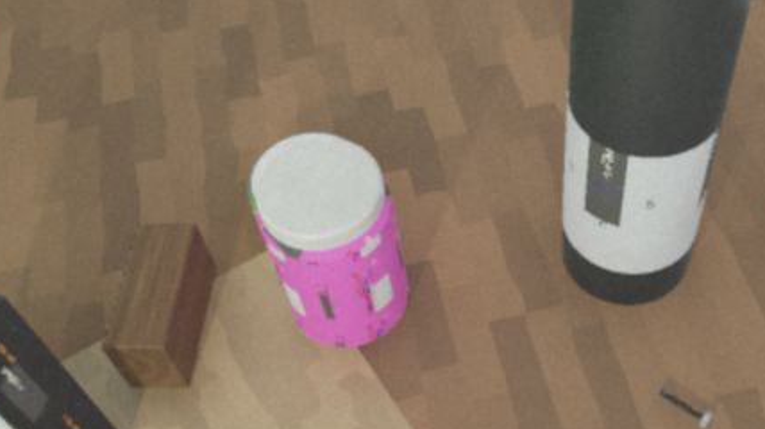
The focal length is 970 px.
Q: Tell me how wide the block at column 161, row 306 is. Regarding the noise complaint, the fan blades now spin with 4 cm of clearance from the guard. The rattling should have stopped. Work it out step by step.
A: Distance from the camera ≈ 61.1 cm
Opposite edges: (117, 295), (204, 315)
Apparent size = sqrt((204 - 117)^2 + (315 - 295)^2) = 89 px
Actual size = distance from the camera * apparent size / focal length = 61.1 * 89 / 970 = 5.6 cm
